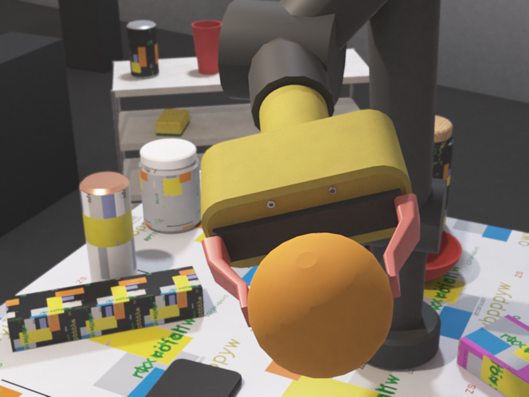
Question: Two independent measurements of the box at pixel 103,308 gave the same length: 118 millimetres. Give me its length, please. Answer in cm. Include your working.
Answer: True size ≈ 11.8 cm, as given
There's nothing to calculate: the length is 11.8 cm.
